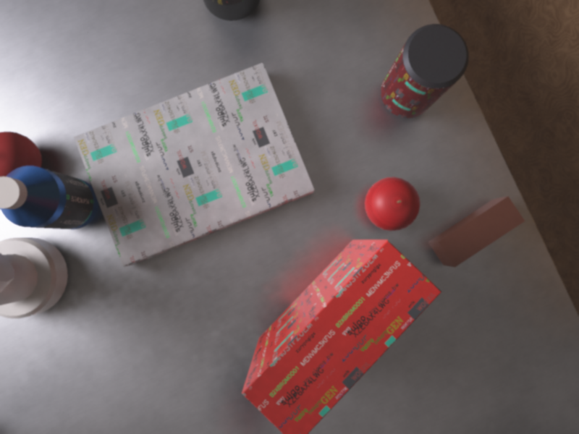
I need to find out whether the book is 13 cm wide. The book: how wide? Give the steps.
Distance from the camera ≈ 54.8 cm
Edge pixels: (167, 100), (219, 229)
Apparent size = √((219 - 167)² + (229 - 100)²) = 139 px
Focal length ≈ 460 px
Real size = distance from the camera · apparent size / focal length = 54.8 · 139 / 460 = 16.6 cm
